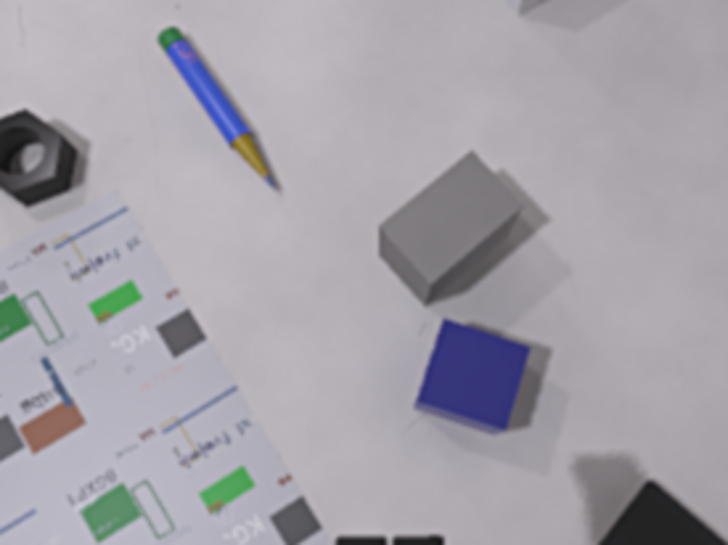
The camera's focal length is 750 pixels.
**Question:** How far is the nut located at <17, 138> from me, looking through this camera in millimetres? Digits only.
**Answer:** 334

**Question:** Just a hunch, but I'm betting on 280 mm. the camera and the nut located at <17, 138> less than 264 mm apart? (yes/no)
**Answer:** no

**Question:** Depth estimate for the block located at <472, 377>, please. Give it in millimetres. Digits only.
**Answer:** 280

